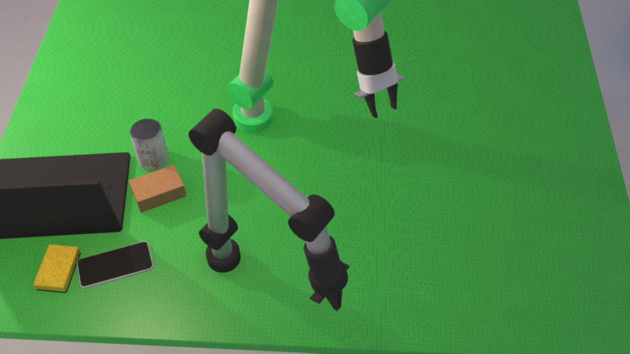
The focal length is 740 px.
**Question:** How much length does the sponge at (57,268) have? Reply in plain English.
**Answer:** About 11 centimetres.

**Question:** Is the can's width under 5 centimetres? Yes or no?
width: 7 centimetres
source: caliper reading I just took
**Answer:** no

